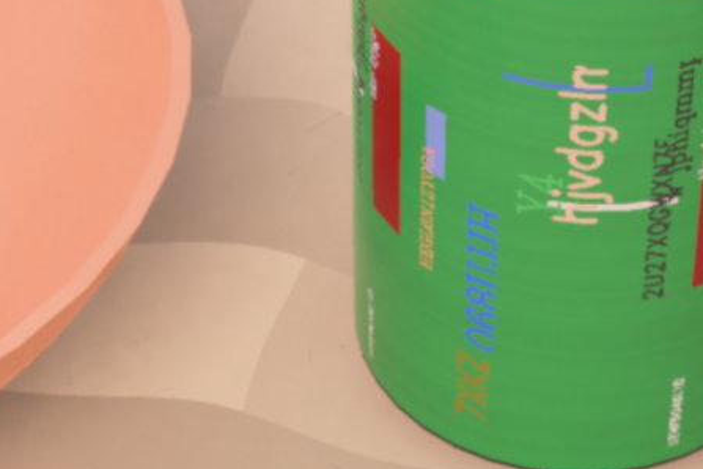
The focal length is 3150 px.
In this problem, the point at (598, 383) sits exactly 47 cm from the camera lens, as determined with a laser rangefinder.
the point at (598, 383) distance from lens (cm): 47
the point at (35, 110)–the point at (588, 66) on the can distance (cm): 13
